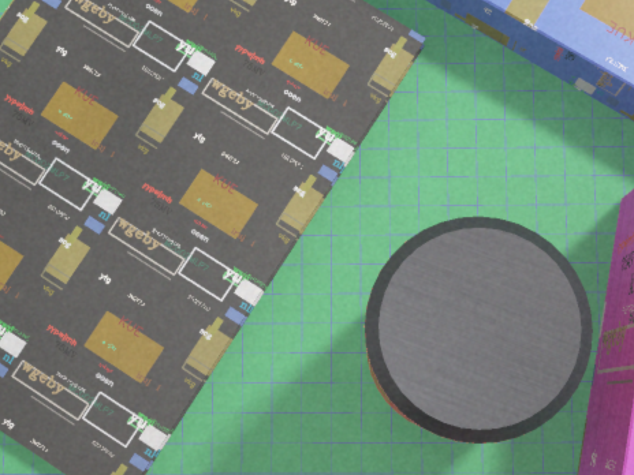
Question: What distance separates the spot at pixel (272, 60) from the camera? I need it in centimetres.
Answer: 46.2

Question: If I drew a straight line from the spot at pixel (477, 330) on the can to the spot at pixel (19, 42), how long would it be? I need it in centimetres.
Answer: 23.8

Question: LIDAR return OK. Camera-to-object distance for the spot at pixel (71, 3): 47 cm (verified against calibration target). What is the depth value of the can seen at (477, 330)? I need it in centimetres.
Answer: 33.2

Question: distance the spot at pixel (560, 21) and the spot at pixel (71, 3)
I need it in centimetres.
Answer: 19.4

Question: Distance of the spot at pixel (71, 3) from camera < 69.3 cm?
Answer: yes

